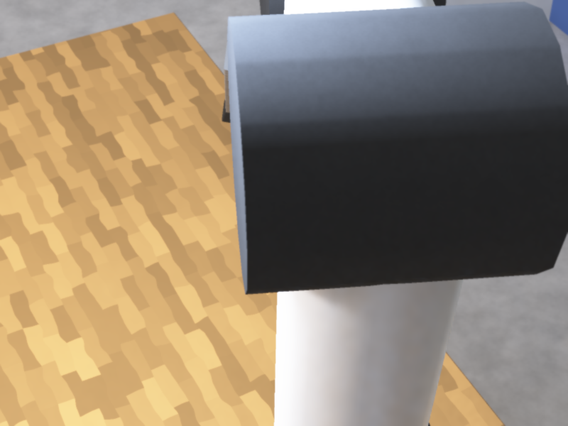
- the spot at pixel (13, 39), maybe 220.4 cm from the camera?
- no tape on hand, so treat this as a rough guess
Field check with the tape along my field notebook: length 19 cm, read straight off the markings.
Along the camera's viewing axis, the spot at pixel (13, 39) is 288.2 cm out.
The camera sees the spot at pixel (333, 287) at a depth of 43.9 cm.
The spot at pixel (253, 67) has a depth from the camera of 39.3 cm.
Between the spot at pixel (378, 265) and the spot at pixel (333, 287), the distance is 3.2 cm.
